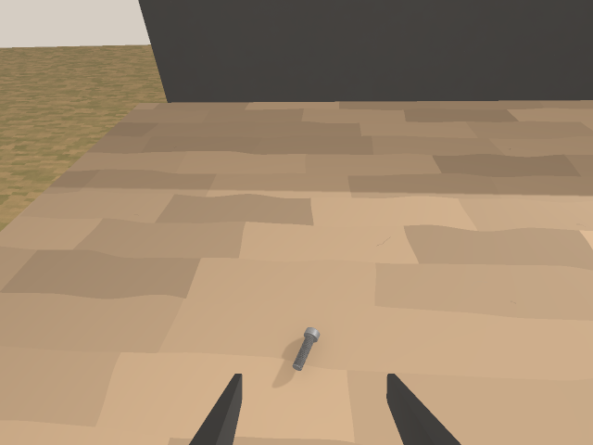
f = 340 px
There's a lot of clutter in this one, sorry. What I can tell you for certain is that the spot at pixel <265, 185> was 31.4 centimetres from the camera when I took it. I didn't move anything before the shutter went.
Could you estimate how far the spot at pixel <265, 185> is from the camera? 31.4 centimetres
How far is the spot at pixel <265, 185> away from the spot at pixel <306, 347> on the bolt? Approx. 16.7 centimetres
